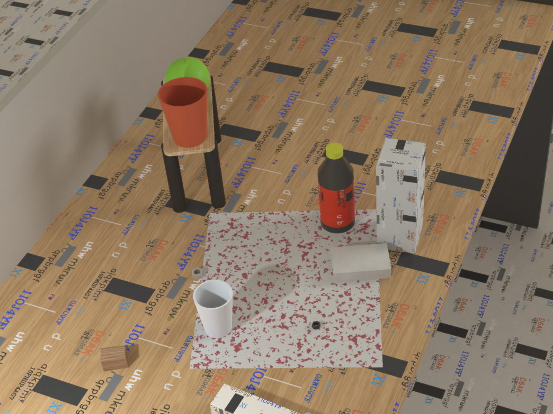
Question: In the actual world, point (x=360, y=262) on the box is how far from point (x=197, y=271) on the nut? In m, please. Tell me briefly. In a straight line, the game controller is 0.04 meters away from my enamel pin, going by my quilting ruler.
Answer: Somewhere around 0.29 meters.

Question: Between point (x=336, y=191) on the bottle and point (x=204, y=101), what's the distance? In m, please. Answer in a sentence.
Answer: I'd say 0.28 meters.

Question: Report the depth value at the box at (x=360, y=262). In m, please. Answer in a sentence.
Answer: I'd estimate 1.81 meters.

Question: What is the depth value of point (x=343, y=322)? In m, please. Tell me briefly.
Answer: Close to 1.74 meters.

